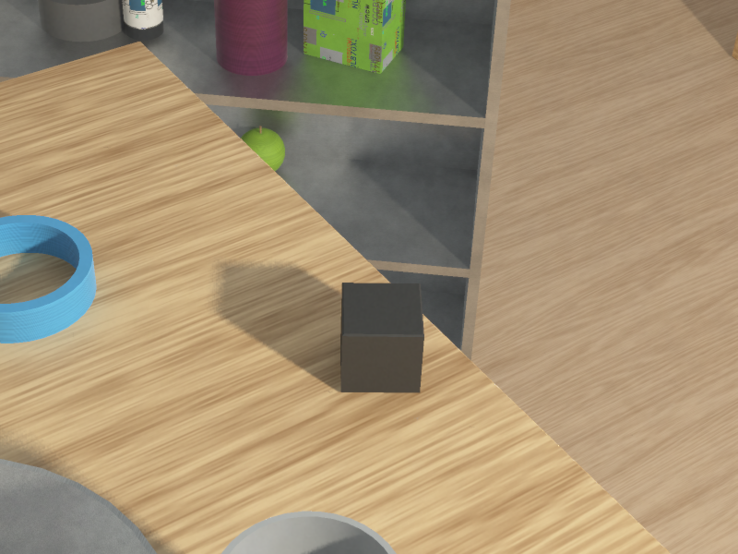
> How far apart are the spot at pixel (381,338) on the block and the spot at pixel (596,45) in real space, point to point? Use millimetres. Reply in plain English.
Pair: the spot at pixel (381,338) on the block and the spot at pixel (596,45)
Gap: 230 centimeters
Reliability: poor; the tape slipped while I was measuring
They're about 1844 millimetres apart.
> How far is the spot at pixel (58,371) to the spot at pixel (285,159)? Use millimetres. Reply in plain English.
approx 1039 millimetres
